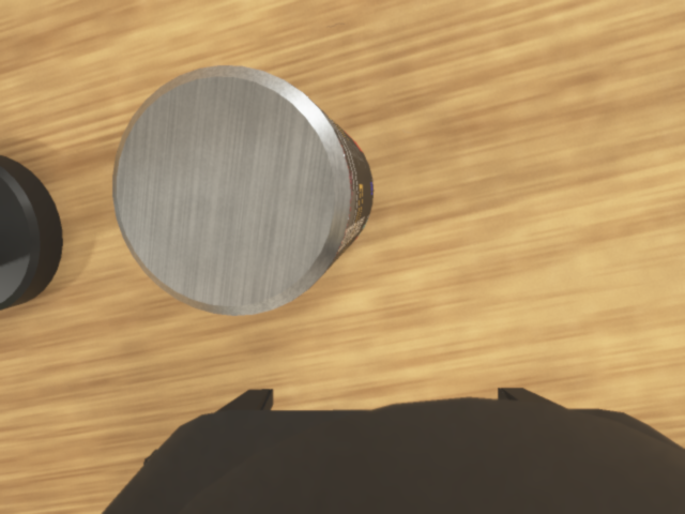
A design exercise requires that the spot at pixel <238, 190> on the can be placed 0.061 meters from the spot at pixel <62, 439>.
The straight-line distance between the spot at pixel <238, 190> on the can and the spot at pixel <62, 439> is 0.245 meters.
